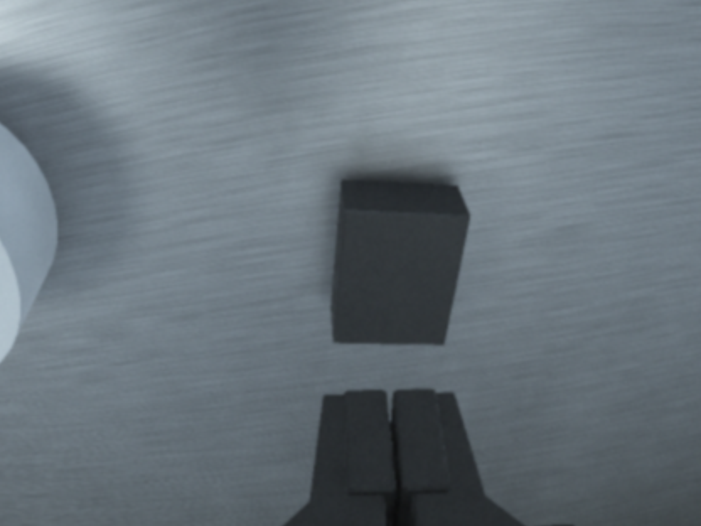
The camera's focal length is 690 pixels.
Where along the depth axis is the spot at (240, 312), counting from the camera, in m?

approximately 0.291m

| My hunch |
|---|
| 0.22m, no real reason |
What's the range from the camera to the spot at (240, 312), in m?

approximately 0.291m

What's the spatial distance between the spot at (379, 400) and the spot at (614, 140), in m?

approximately 0.186m

